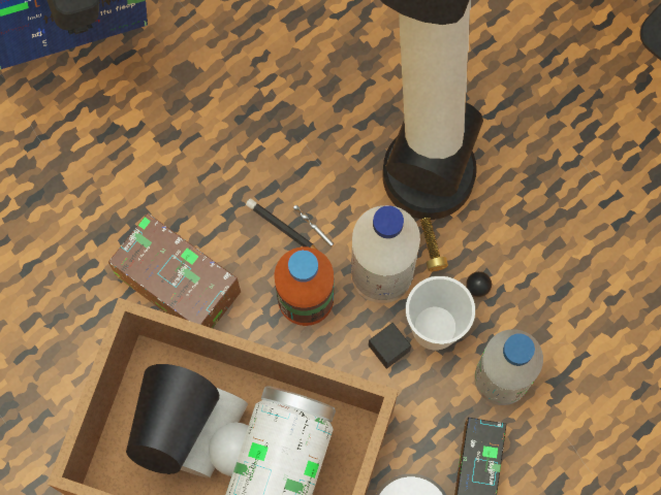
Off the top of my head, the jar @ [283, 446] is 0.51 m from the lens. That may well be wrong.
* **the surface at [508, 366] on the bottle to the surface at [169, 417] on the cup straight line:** 0.34 m
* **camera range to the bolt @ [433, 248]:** 1.69 m
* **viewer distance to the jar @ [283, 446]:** 1.48 m
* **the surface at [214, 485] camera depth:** 1.63 m
